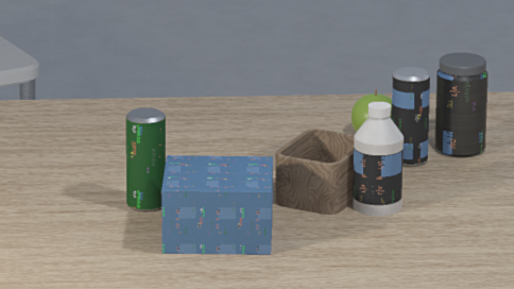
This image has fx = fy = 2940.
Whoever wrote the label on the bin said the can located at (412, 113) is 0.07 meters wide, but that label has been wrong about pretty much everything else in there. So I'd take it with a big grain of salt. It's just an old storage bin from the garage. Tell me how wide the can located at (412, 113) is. Approx. 0.05 meters
